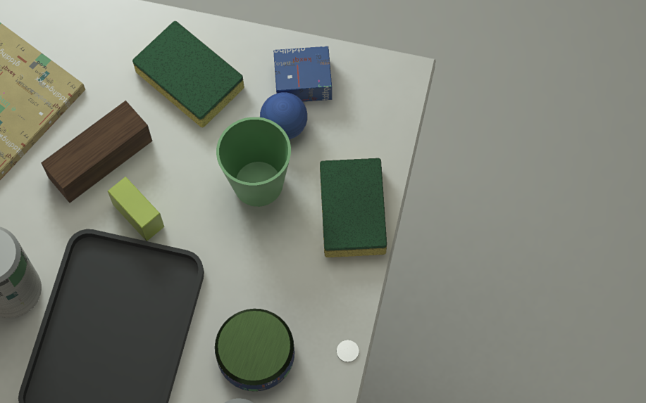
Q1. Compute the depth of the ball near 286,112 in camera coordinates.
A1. 1.63 m

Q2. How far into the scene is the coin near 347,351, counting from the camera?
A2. 1.58 m

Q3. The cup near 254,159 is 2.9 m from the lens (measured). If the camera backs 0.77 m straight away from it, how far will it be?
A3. 3.67 m

